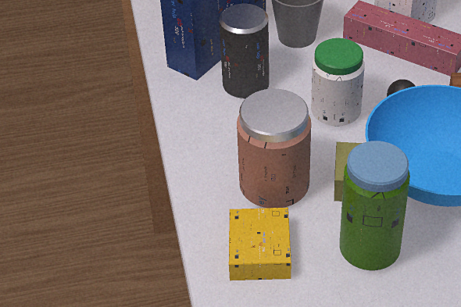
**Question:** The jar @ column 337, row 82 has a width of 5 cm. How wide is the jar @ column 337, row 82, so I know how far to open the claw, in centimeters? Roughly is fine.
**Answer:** 5

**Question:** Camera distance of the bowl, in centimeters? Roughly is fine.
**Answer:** 89

